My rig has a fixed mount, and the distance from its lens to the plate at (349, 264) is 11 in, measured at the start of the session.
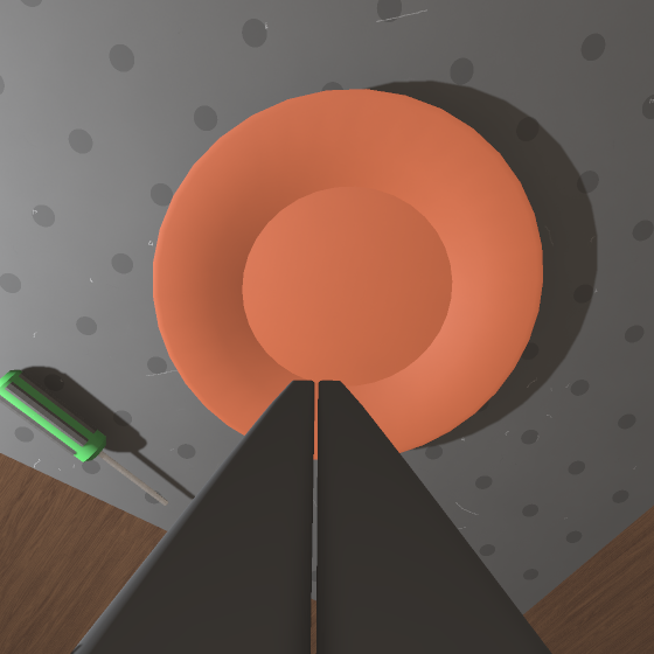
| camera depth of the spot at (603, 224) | 11 in |
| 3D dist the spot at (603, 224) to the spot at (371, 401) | 6.6 in |
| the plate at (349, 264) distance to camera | 11 in |
